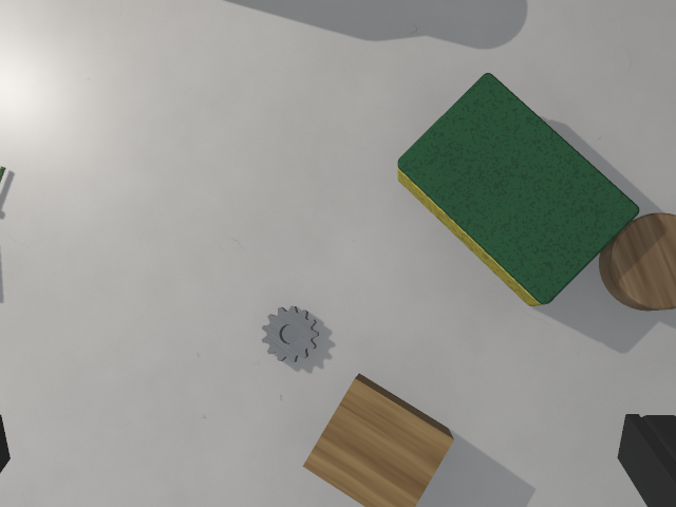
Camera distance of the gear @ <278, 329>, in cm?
30.5
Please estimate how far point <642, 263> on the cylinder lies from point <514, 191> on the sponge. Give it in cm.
6.3
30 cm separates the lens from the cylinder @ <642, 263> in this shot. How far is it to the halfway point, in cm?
15
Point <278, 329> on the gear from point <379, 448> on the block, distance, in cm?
7.6
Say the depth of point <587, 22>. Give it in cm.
33.7
